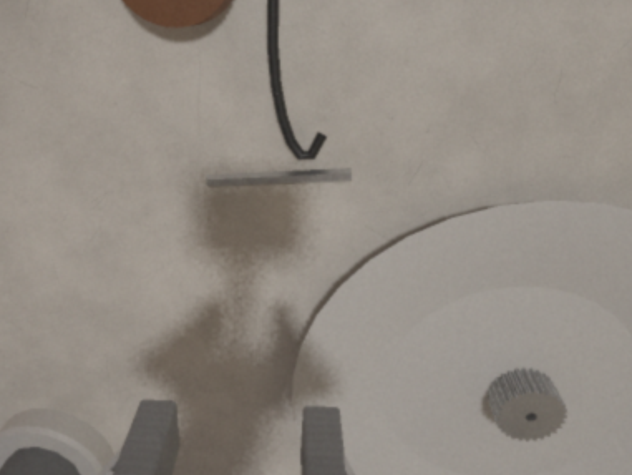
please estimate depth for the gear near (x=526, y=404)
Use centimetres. about 29 centimetres
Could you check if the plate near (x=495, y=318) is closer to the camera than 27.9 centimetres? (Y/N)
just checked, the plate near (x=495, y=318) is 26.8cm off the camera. Y
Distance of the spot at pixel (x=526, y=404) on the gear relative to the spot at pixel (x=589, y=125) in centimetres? about 14.4 centimetres
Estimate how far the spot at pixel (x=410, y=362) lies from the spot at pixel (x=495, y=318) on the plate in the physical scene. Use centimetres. about 5.2 centimetres
